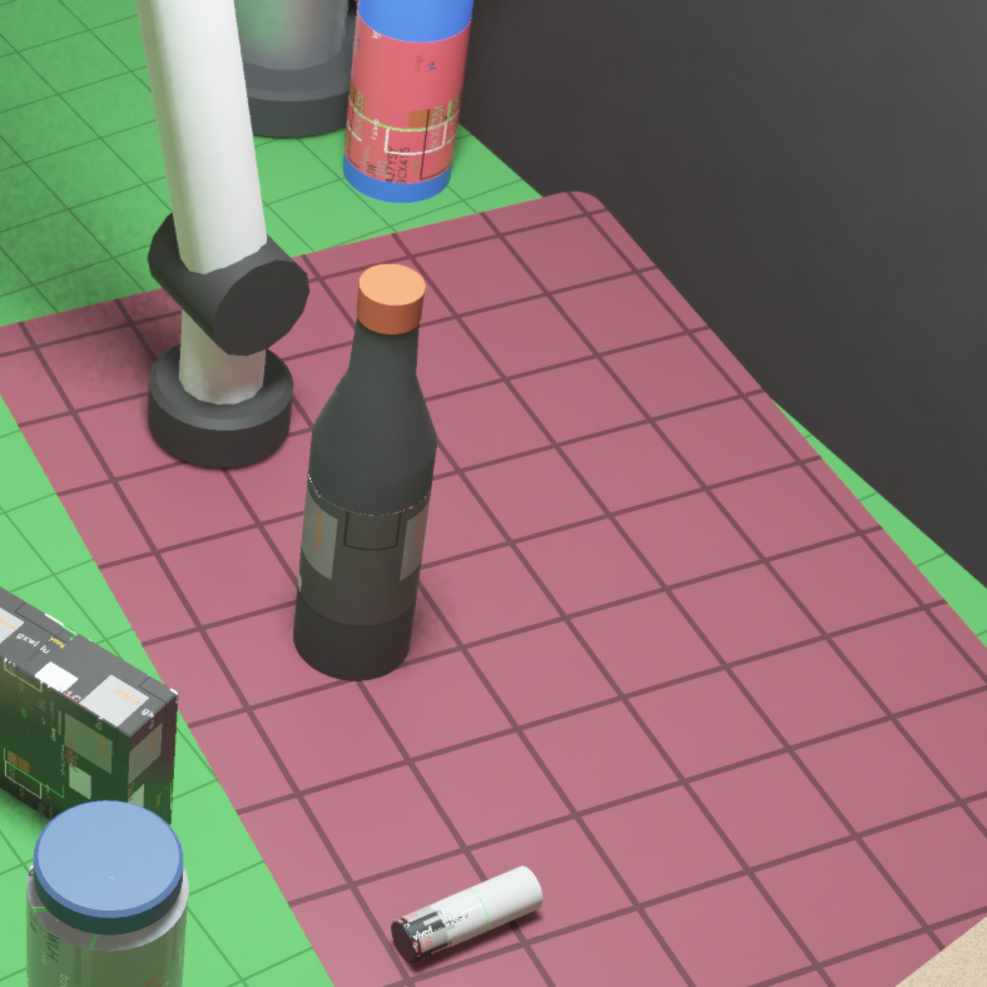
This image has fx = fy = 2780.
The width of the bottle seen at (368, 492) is 58 millimeters.
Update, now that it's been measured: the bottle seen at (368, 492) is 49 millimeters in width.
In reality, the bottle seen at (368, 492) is 49 millimeters wide.
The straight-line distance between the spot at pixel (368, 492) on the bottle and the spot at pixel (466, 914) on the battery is 170 millimeters.
